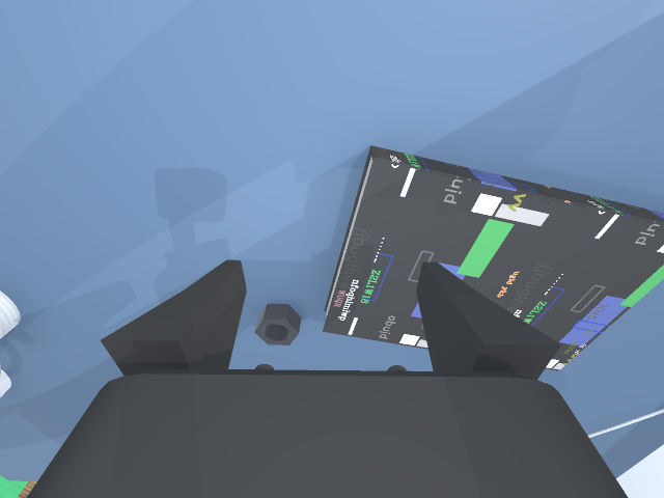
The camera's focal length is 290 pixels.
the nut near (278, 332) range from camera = 25.4 cm
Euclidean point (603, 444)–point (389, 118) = 49 cm
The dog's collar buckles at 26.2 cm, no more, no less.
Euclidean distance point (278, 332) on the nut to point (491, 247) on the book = 17.8 cm
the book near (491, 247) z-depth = 18 cm
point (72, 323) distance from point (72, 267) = 7.4 cm
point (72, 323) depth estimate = 26.9 cm
